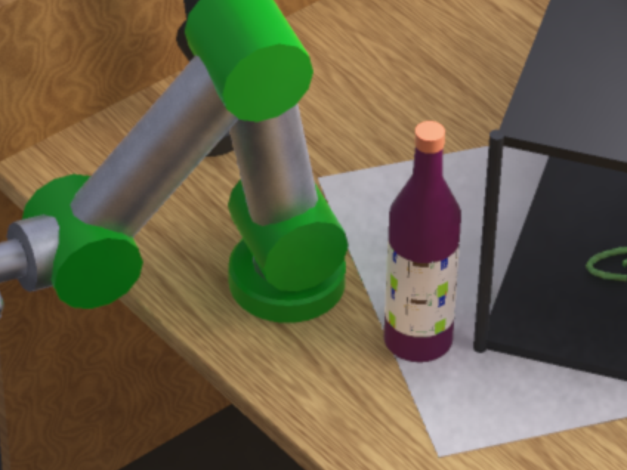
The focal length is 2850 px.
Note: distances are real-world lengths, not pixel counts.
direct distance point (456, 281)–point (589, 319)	0.17 m.
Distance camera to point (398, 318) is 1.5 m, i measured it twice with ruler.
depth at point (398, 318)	1.5 m.
